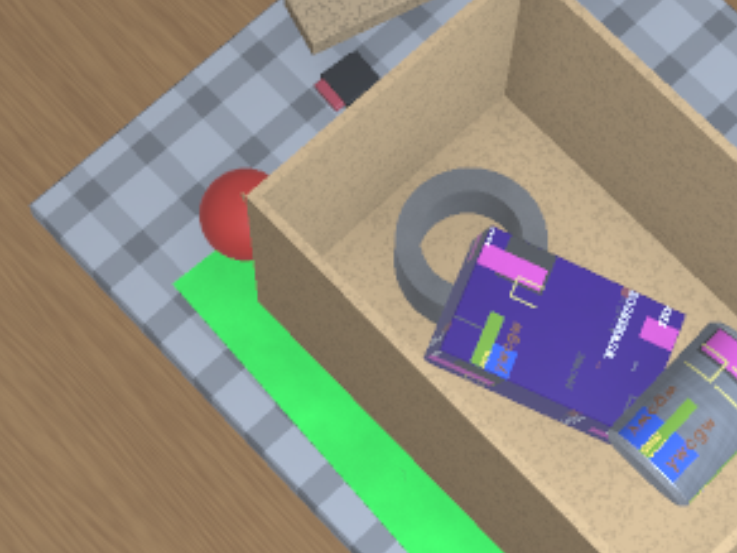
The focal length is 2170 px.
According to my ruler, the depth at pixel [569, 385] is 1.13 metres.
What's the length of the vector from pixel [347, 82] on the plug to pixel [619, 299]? 0.22 metres
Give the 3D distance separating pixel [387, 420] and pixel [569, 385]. 0.1 metres
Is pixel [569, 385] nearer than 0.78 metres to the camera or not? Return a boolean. false
